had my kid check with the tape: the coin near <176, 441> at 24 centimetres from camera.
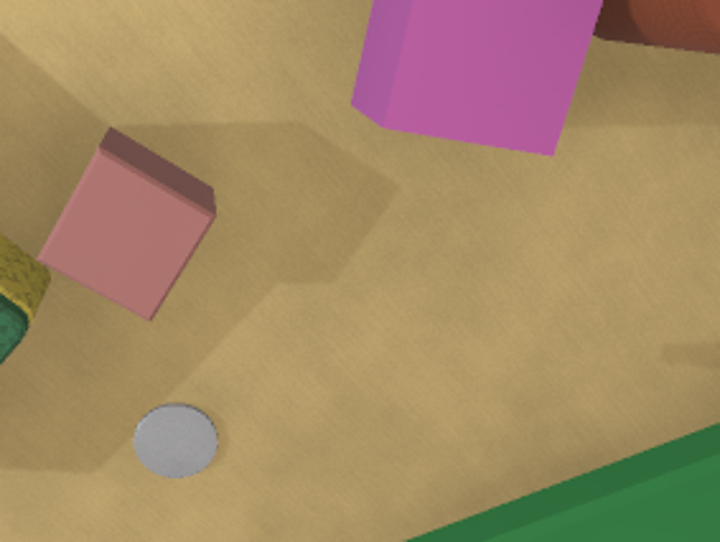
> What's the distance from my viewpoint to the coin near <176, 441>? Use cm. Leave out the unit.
24
